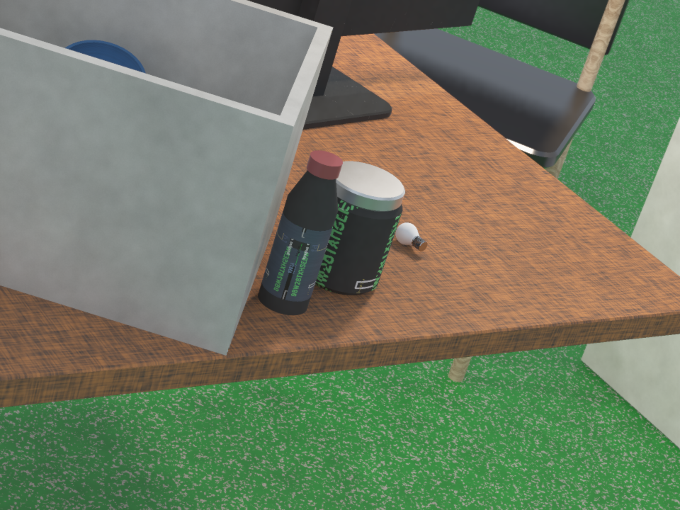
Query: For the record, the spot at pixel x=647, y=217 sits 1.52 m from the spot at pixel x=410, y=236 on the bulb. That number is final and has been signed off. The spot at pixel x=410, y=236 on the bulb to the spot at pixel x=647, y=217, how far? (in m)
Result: 1.52 m
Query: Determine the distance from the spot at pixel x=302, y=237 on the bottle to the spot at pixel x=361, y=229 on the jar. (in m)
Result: 0.09 m
